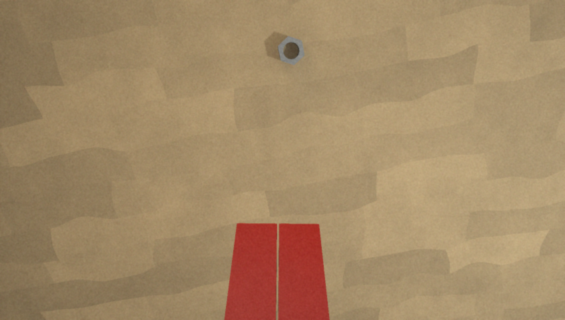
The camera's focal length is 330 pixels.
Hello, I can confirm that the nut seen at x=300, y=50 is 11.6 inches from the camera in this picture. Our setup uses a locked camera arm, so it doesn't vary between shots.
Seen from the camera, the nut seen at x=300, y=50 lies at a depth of 11.6 inches.
